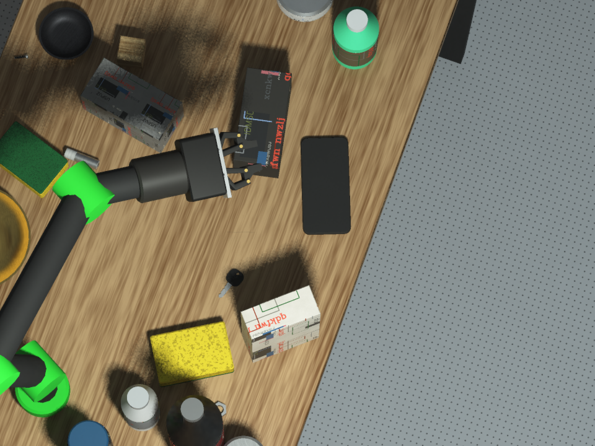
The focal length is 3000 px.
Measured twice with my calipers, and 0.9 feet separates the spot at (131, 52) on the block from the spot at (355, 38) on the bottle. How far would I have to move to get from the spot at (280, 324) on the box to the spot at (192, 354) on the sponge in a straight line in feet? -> Straight line: 0.5 feet.
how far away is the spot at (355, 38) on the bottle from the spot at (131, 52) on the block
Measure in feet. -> 0.9 feet, as you mentioned.
